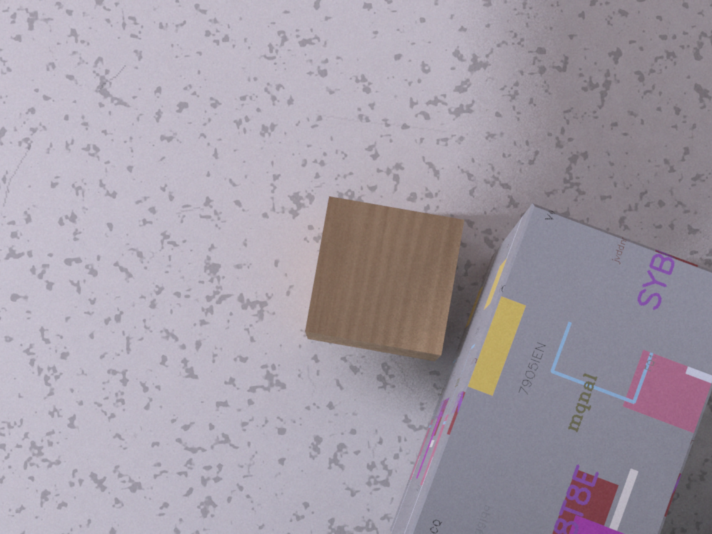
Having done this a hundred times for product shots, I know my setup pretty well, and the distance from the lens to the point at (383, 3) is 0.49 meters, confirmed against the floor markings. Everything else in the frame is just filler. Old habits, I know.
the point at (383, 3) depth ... 0.49 meters
